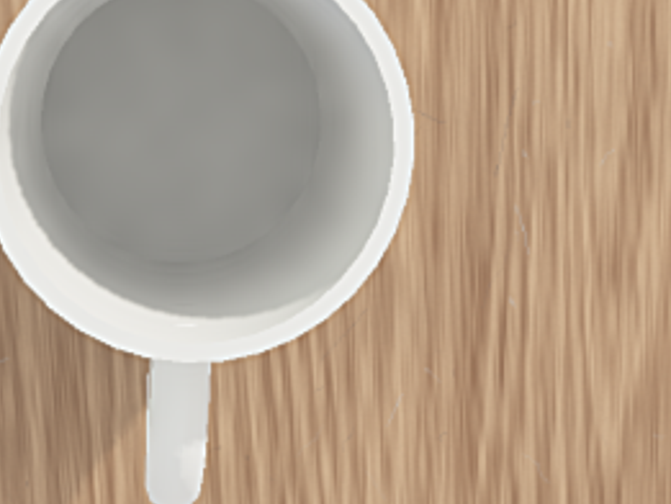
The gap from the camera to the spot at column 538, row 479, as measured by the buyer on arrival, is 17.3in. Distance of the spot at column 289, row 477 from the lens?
About 16.8in

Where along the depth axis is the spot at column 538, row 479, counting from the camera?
17.3in

